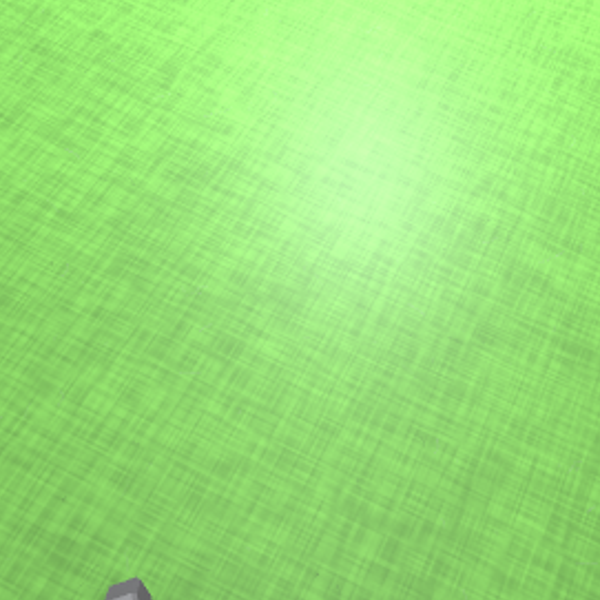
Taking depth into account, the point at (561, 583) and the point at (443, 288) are 16.1 centimetres apart.
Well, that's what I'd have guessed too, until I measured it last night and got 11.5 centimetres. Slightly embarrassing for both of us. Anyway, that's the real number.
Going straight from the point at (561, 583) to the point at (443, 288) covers 11.5 centimetres.
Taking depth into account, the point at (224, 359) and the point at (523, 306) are 11.6 centimetres apart.
